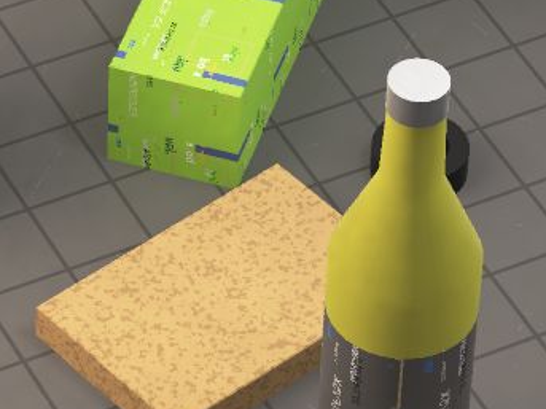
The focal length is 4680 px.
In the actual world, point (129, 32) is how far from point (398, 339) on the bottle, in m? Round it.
0.4
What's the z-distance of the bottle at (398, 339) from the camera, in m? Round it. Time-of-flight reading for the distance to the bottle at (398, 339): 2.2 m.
2.2
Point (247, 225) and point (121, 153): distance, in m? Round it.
0.1
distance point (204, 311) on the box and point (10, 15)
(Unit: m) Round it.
0.3
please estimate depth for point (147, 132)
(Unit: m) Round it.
2.5
